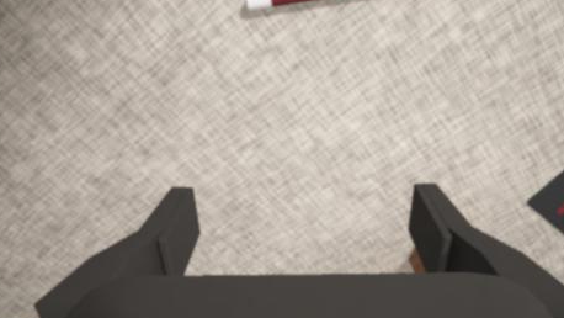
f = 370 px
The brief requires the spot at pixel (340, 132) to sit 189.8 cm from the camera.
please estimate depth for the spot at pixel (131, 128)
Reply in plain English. Somewhere near 23.2 cm.
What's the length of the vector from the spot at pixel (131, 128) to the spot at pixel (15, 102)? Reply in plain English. approx 6.8 cm
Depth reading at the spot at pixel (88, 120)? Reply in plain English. The camera is 23.1 cm from the spot at pixel (88, 120).
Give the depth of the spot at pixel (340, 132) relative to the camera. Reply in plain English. The depth is 23 cm.
